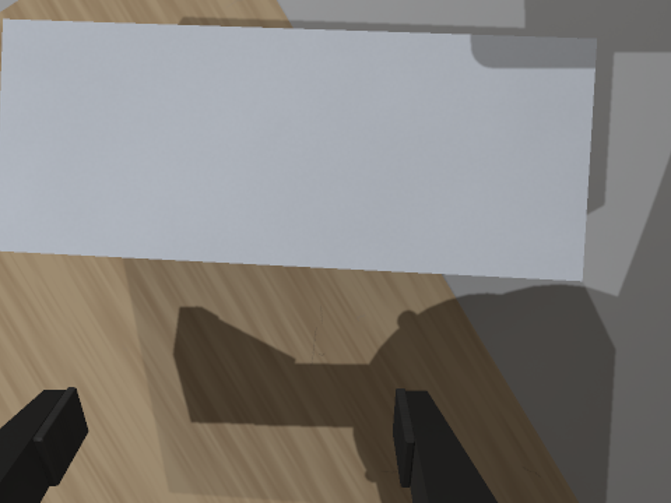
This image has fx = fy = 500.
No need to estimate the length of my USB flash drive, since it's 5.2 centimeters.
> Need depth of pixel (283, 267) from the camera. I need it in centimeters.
Depth: 17.3 centimeters.
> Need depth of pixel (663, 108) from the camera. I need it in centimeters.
That's 17.1 centimeters.
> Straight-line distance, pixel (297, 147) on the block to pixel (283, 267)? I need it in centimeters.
7.1 centimeters
